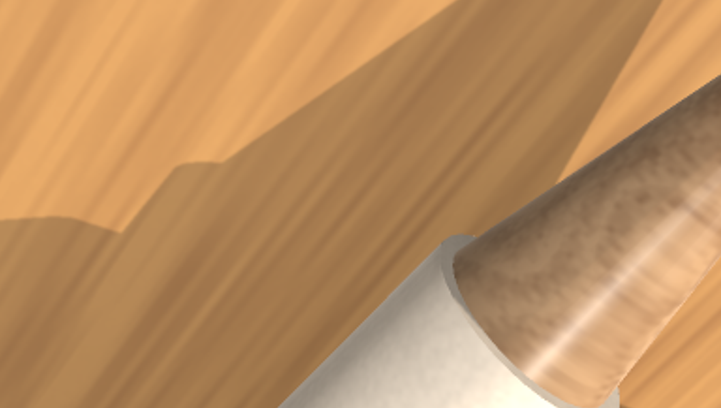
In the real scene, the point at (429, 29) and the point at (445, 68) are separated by 4 millimeters, point to point.
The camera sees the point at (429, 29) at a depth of 86 millimeters.
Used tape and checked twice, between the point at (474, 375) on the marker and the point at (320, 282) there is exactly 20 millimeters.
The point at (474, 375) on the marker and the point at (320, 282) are 20 millimeters apart.
